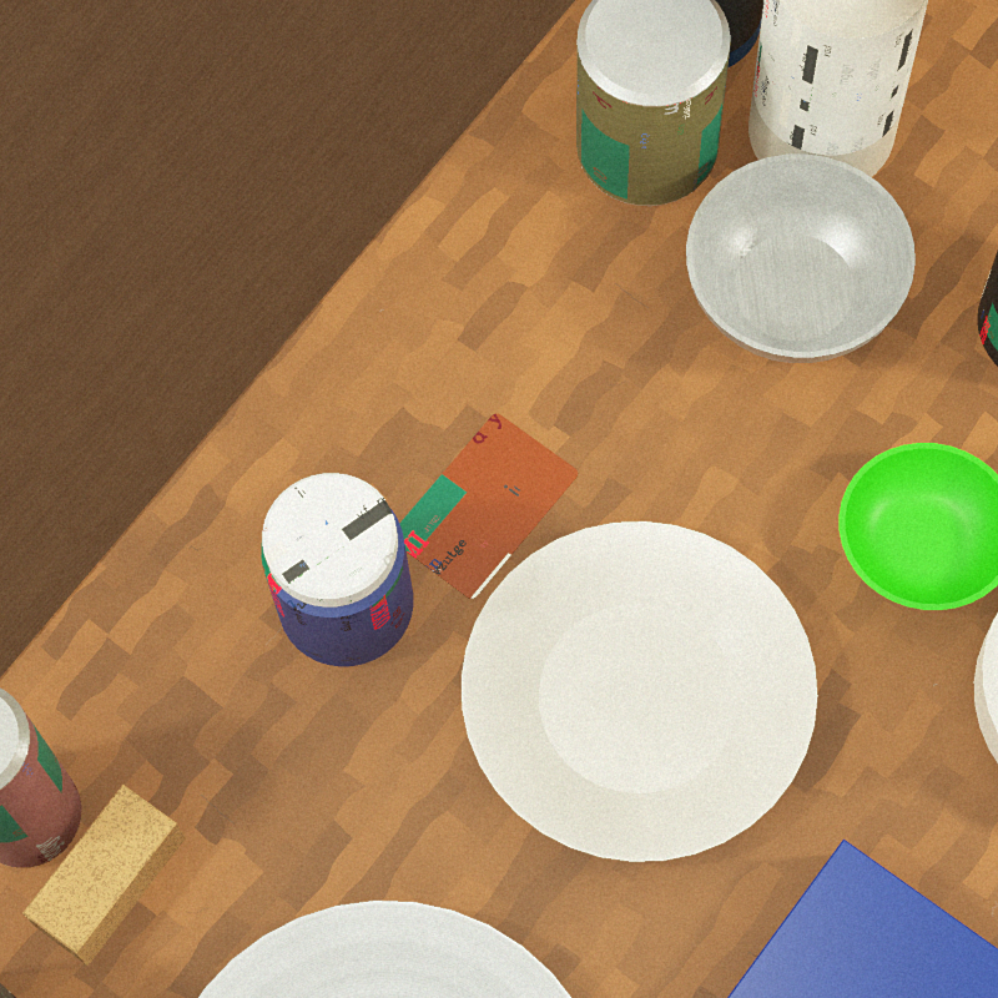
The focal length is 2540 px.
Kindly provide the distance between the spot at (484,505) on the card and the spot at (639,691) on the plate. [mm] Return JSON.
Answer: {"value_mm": 123}
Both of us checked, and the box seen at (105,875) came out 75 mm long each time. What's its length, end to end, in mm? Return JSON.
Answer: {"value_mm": 75}
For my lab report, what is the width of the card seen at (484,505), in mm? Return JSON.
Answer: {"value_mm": 53}
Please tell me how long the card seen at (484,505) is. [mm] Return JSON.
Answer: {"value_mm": 84}
